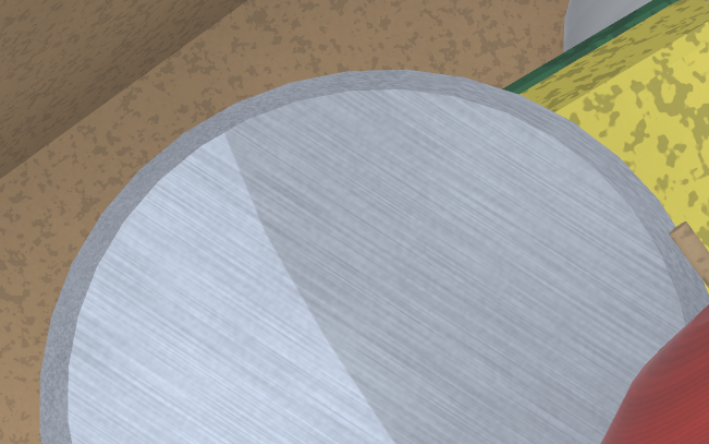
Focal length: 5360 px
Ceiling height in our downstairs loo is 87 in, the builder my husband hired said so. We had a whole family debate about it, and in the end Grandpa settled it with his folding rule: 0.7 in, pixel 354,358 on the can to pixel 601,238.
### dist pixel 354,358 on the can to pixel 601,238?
According to the information above, 0.7 in.

